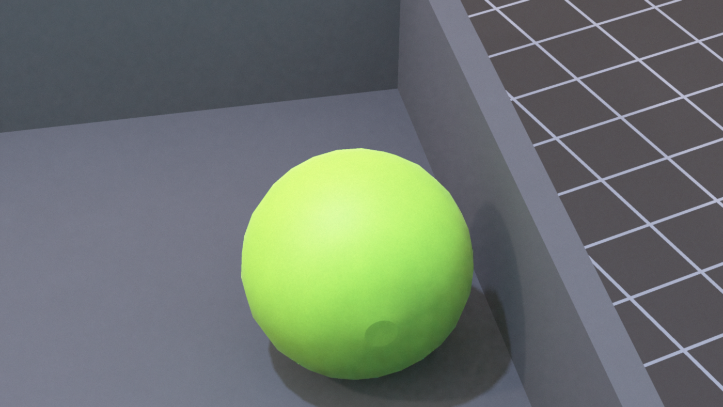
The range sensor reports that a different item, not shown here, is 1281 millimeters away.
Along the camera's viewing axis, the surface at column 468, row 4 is 884 millimeters out.
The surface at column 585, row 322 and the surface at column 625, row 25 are 312 millimeters apart.
